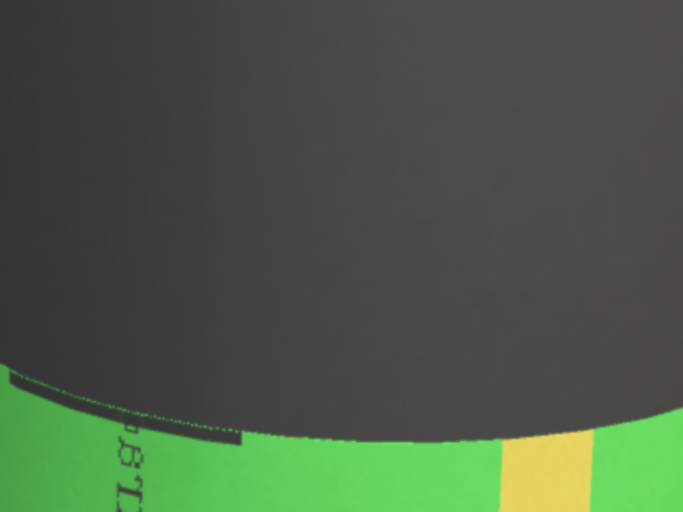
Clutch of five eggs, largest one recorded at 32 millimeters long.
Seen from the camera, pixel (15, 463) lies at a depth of 808 millimeters.
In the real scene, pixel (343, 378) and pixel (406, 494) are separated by 13 millimeters, point to point.
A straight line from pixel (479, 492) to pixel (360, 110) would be 41 millimeters long.
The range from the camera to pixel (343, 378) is 788 millimeters.
